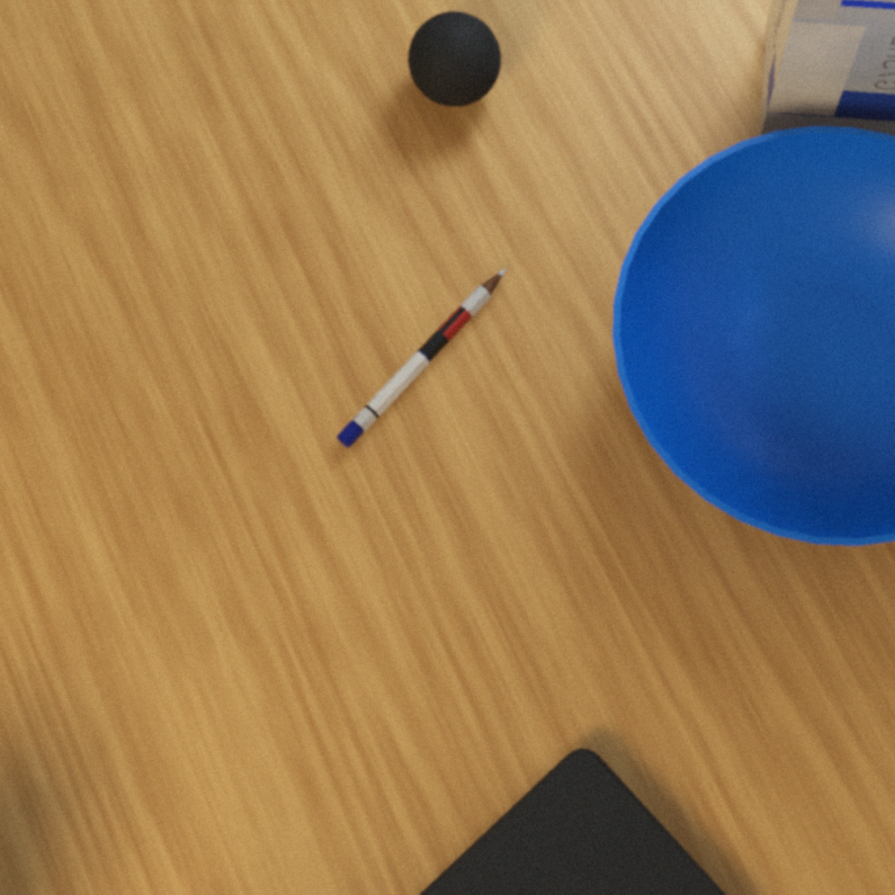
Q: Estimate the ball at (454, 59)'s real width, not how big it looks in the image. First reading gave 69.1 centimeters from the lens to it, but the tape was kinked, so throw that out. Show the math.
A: Depth ~ 69.1 cm
Edges: (413, 79), (496, 38)
Size in pixels = sqrt((496 - 413)**2 + (79 - 38)**2) = 93 px
Focal length ~ 1540 px
Physical size = depth * size in pixels / focal length = 69.1 * 93 / 1540 = 4.2 cm
